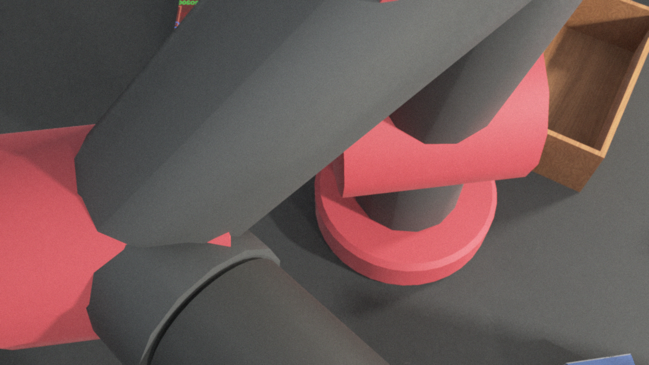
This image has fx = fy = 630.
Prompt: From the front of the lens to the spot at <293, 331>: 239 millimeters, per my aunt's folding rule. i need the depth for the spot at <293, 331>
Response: 239 millimeters.

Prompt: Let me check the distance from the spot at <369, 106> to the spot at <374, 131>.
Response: 125 millimeters.

